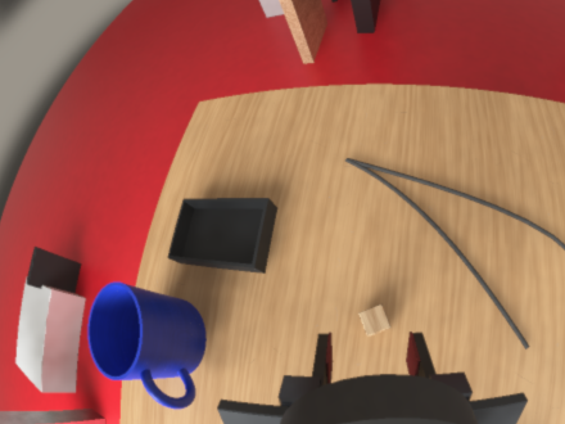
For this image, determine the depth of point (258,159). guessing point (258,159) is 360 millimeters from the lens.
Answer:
342 millimeters
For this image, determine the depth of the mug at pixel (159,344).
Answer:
223 millimeters
